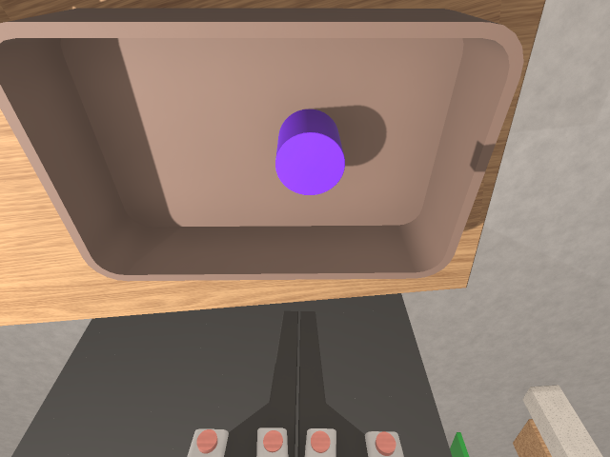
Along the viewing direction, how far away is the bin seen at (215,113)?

Close to 24.9 cm.

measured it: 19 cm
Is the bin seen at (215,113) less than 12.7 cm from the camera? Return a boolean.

false

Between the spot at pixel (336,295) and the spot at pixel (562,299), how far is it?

143.1 cm

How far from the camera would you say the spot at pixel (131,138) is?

It's 19.8 cm away.

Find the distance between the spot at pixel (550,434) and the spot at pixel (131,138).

215.3 cm

